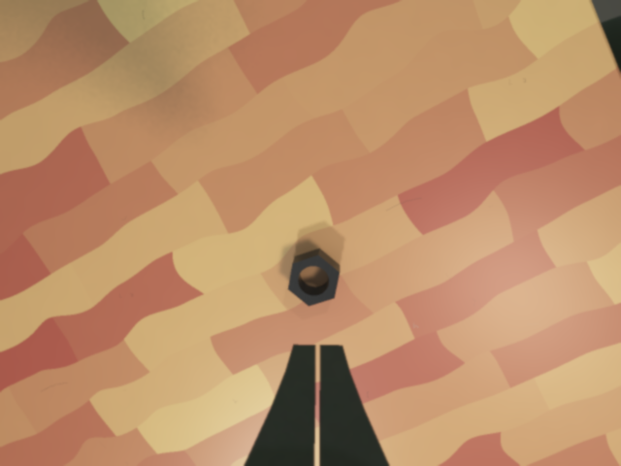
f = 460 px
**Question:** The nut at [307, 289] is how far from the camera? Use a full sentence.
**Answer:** The camera sees the nut at [307, 289] at a depth of 25.5cm.

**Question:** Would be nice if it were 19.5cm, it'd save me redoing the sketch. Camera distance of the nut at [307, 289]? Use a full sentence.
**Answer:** Relative to the camera, the nut at [307, 289] sits at a depth of 25.5cm.

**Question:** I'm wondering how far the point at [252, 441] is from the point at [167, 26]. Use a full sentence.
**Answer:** In the real scene, the point at [167, 26] and the point at [252, 441] are separated by 24.4cm, point to point.

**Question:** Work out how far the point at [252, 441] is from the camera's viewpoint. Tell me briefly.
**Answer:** Measured from the camera, the point at [252, 441] is 29.1cm away.

